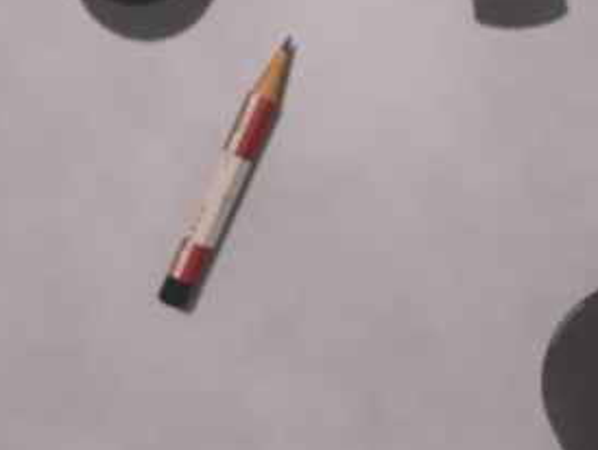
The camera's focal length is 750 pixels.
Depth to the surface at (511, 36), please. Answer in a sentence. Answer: Seen from the camera, the surface at (511, 36) lies at a depth of 22.7 centimeters.
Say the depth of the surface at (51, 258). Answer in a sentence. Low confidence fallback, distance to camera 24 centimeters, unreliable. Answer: The surface at (51, 258) has a depth from the camera of 25.6 centimeters.
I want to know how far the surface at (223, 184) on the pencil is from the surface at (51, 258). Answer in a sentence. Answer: A string stretched from the surface at (223, 184) on the pencil to the surface at (51, 258) would measure 6.2 centimeters.
